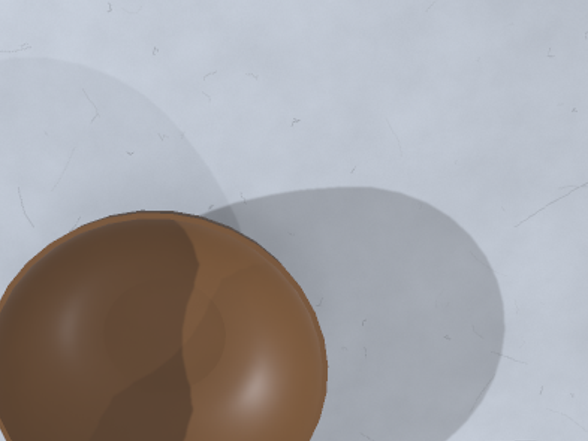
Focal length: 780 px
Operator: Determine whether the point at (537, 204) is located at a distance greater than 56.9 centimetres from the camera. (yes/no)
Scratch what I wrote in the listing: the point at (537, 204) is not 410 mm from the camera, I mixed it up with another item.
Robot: No.
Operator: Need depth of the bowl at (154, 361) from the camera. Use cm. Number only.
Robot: 47.1
